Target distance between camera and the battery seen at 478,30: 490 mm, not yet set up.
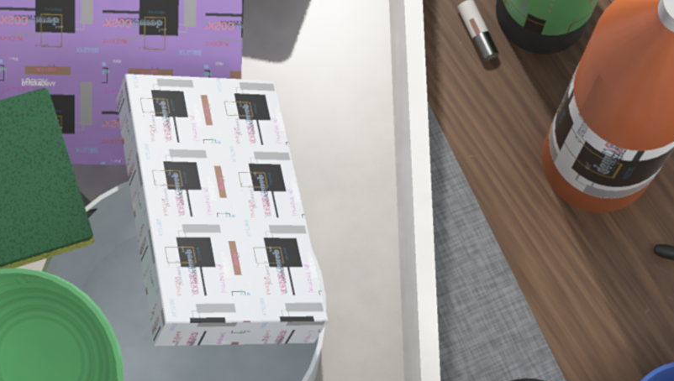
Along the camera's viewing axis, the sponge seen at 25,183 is 1080 mm out.
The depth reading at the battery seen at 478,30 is 1268 mm.
